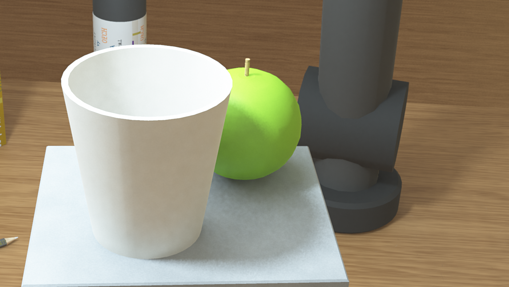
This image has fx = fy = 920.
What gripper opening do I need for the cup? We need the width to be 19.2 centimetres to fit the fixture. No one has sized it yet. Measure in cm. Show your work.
Depth ≈ 45.6 cm
Opposite edges: (78, 165), (221, 134)
Span in the image = √((221 - 78)² + (165 - 134)²) = 146 px
Physical span = depth · span in the image / focal length = 45.6 · 146 / 920 = 7.2 cm
